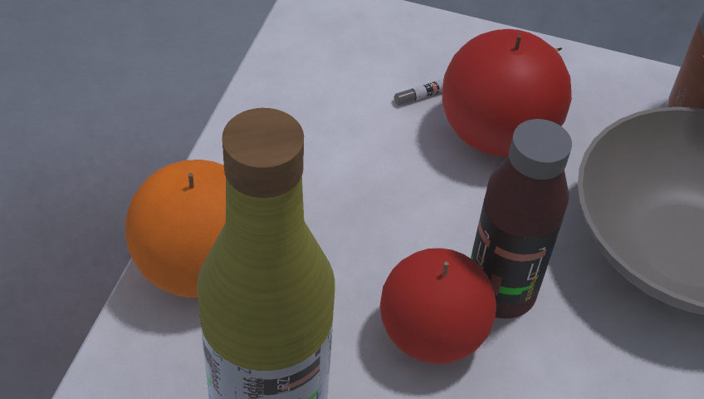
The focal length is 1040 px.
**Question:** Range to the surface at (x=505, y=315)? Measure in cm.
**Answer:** 61.2

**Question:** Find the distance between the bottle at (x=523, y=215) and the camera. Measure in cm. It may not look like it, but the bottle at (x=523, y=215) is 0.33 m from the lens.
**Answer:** 33

